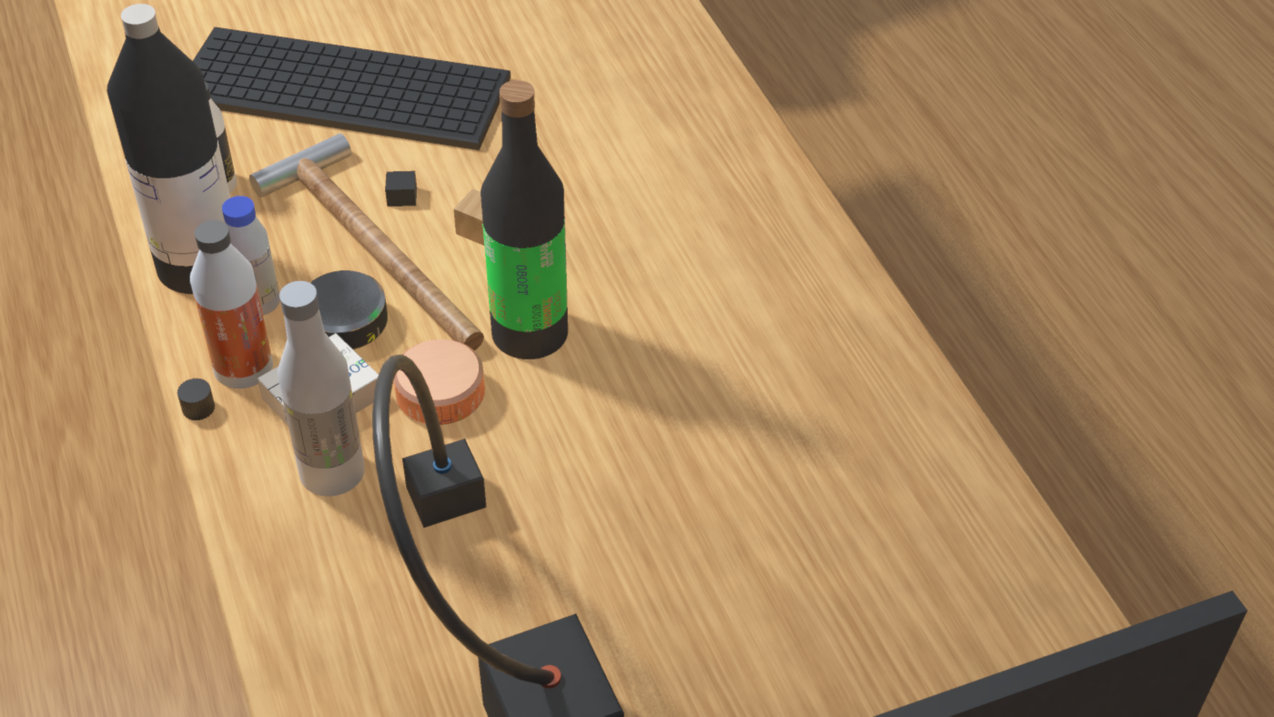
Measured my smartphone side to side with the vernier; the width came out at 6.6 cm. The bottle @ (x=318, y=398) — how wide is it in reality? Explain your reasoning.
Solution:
Distance: about 148.3 cm
Edges: (281, 394), (349, 382)
Apparent span = sqrt((349 - 281)^2 + (394 - 382)^2) = 69 px
Focal length: about 1730 px
True span = distance * apparent span / focal length = 148.3 * 69 / 1730 = 5.9 cm
